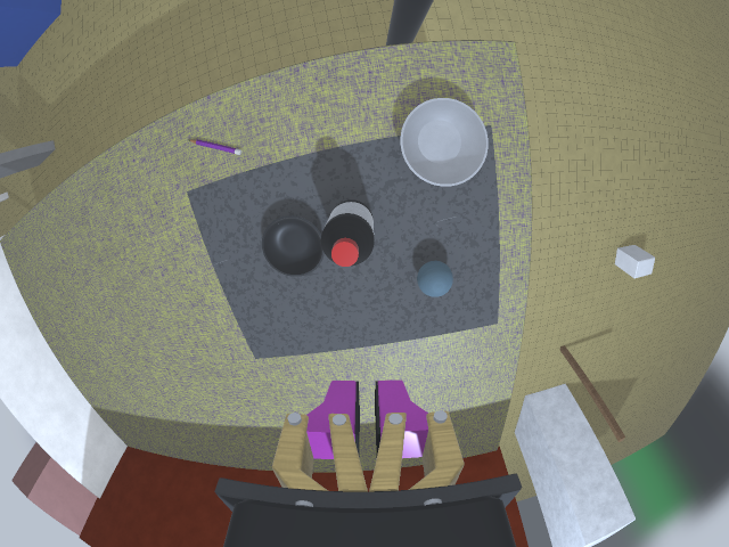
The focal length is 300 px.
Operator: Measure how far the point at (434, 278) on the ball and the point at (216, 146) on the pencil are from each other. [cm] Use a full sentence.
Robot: Between the point at (434, 278) on the ball and the point at (216, 146) on the pencil, the distance is 38.6 centimeters.
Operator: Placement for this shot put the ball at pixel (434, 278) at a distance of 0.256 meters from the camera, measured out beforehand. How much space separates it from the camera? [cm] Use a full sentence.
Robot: The z-distance from the camera to the ball at pixel (434, 278) is 25.6 centimeters.
